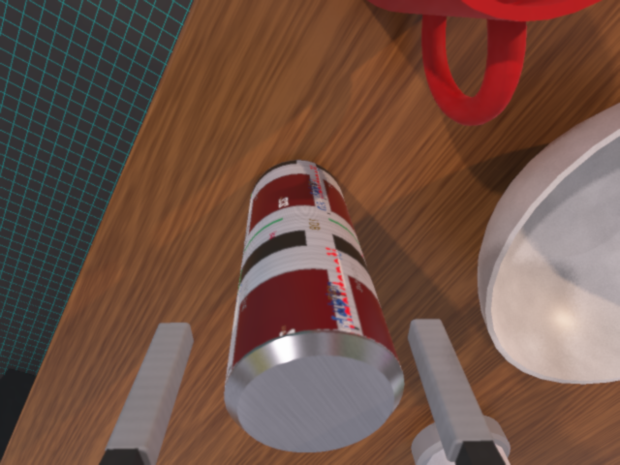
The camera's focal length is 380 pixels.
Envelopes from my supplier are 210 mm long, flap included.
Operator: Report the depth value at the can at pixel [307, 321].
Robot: 100 mm.
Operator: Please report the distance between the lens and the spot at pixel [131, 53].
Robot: Depth: 789 mm.
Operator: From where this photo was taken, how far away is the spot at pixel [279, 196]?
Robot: Depth: 169 mm.
